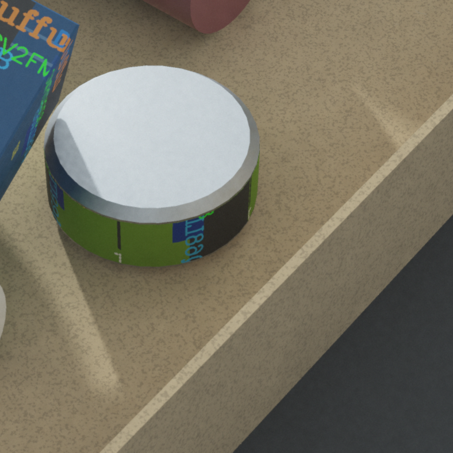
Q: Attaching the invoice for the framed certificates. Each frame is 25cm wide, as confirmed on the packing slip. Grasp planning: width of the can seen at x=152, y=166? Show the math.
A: Depth ≈ 67.4 cm
Edges: (45, 166), (258, 166)
Apparent size = 258 − 45 = 213 px
Focal length ≈ 1740 px
Physical size = depth × apparent size / focal length = 67.4 × 213 / 1740 = 8.3 cm
